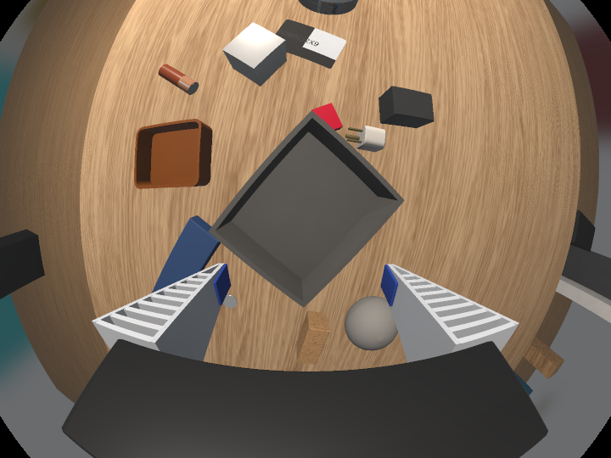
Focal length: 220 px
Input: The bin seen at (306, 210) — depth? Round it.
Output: 25 centimetres
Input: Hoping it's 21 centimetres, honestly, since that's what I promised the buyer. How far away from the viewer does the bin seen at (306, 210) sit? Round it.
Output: 25 centimetres
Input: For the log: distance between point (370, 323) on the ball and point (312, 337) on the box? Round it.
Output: 7 centimetres
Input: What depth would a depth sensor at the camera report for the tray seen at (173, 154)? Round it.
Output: 23 centimetres
